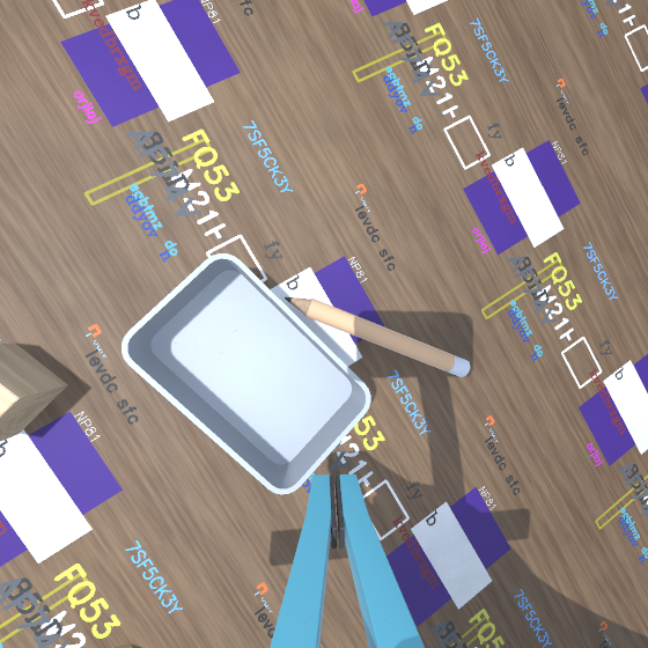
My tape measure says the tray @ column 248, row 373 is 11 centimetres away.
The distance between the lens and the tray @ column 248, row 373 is 11 centimetres.
